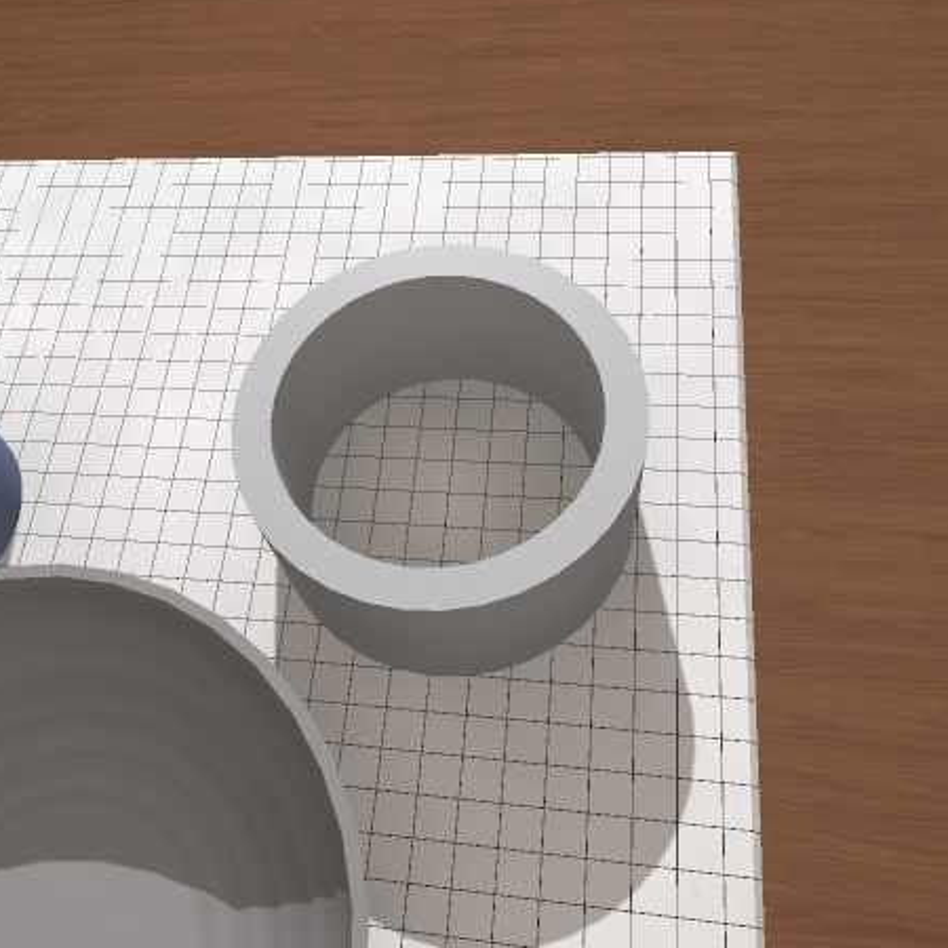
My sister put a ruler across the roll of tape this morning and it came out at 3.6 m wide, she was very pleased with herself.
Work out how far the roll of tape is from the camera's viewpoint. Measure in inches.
11.3 inches
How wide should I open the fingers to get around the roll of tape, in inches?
About 3.6 inches, going by the photo. Is 3.6 m a typo?
